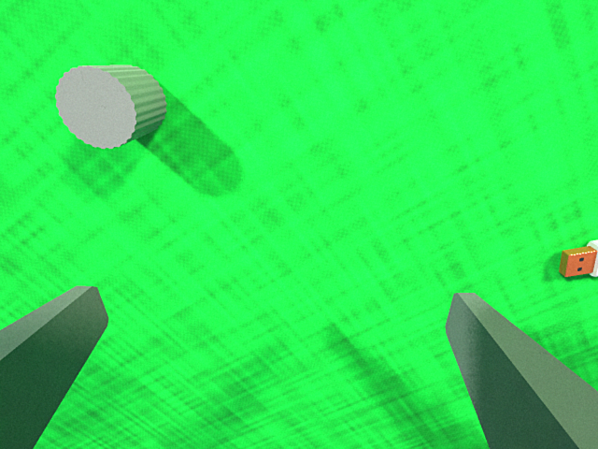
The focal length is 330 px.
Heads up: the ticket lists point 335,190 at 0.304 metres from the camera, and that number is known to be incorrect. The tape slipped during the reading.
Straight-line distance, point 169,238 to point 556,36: 0.168 metres.
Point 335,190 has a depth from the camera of 0.138 metres.
